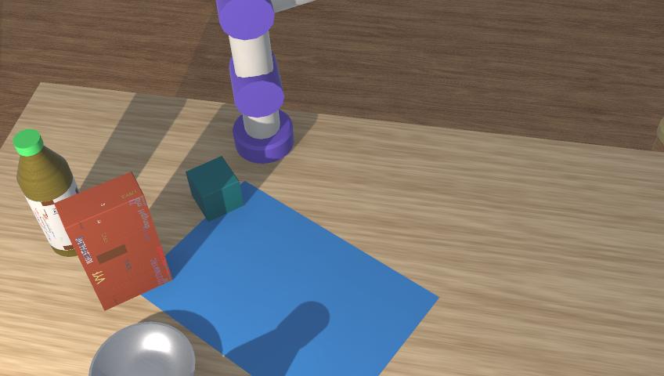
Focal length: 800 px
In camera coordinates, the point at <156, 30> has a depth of 240.5 cm.
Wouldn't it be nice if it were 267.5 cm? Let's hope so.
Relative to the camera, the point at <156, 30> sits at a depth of 240.5 cm.
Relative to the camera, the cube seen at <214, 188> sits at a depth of 101.6 cm.
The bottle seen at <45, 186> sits 91.6 cm from the camera.
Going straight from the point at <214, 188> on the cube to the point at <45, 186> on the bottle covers 20.7 cm.
